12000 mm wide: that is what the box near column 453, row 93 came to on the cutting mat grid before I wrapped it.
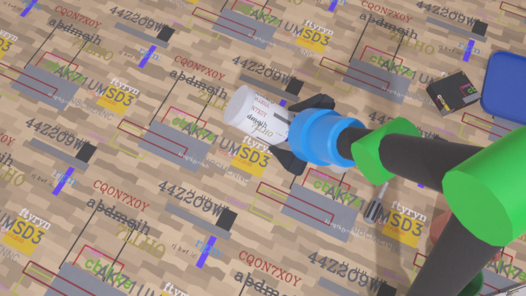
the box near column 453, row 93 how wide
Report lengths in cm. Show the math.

12000 mm can't be right, so I'll go by the picture.
Distance ≈ 95.2 cm
Endpoints: (433, 101), (472, 84)
Apparent span = √((472 − 433)² + (101 − 84)²) = 43 px
Focal length ≈ 430 px
Real span = distance × apparent span ÷ focal length = 95.2 × 43 ÷ 430 = 9.5 cm
